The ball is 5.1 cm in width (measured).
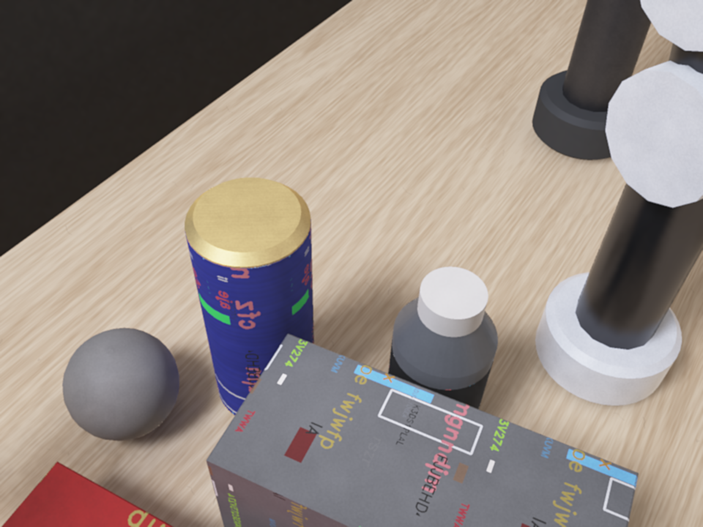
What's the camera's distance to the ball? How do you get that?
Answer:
Physical size = 5.1 cm (given)
Edge pixels: (62, 384), (179, 384)
Size in the image = 179 - 62 = 117 px
Focal length ≈ 720 px
Depth = focal length × physical size / size in the image = 720 × 5.1 / 117 = 31.4 cm
